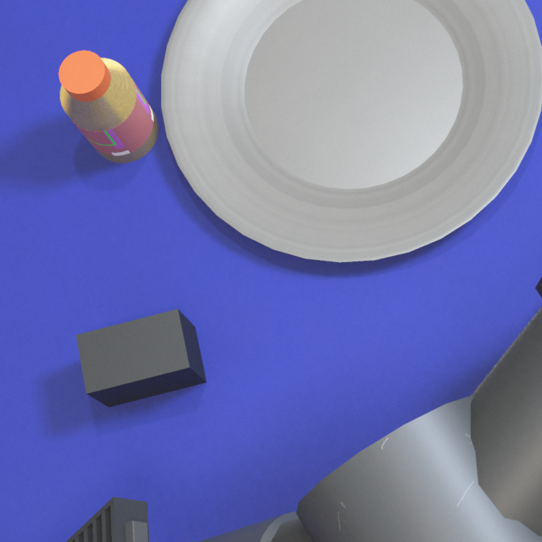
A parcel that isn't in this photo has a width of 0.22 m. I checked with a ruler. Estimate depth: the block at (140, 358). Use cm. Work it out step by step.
Real size ≈ 7.7 cm
Opposite edges: (83, 373), (198, 344)
Apparent size = √((198 − 83)² + (373 − 344)²) = 119 px
Focal length ≈ 1310 px
Depth = focal length × real size / apparent size = 1310 × 7.7 / 119 = 84.8 cm
